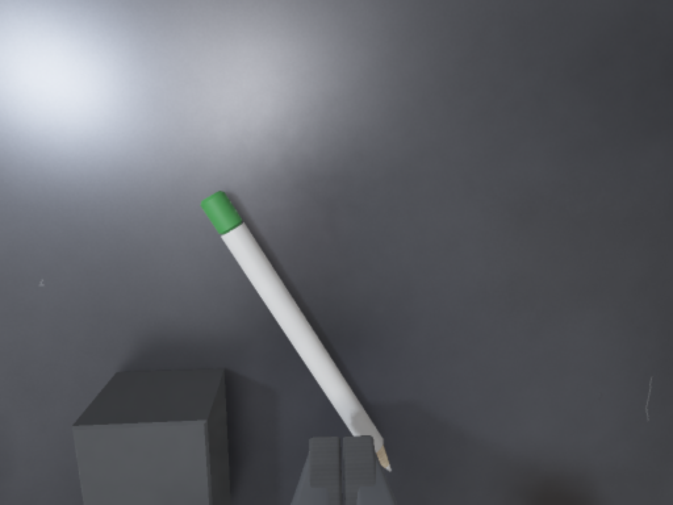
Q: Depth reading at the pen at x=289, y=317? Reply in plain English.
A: Measured from the camera, the pen at x=289, y=317 is 134 millimeters away.
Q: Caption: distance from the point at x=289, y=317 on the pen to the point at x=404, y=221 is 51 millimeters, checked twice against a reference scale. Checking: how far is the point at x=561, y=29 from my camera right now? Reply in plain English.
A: The z-distance from the camera to the point at x=561, y=29 is 129 millimeters.
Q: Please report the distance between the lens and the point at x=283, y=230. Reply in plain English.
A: The depth of the point at x=283, y=230 is 135 millimeters.
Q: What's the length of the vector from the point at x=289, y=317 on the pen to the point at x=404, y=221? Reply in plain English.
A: In the real scene, the point at x=289, y=317 on the pen and the point at x=404, y=221 are separated by 51 millimeters, point to point.
